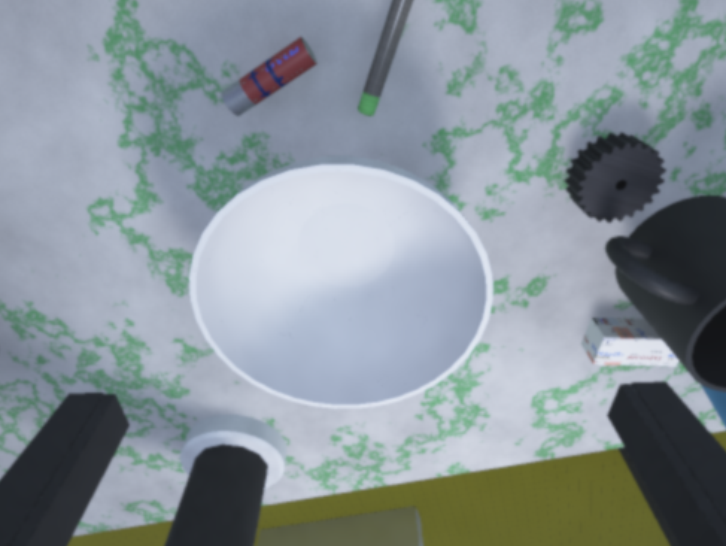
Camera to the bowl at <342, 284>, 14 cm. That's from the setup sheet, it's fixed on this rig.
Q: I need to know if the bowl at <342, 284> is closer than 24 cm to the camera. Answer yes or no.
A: yes
